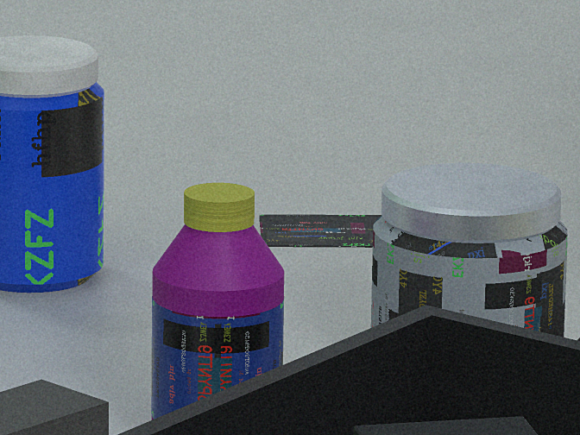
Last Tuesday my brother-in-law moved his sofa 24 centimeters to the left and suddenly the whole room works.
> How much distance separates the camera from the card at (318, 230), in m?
Looks like 2.14m.
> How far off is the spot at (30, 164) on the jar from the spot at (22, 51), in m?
That's roughly 0.06m.
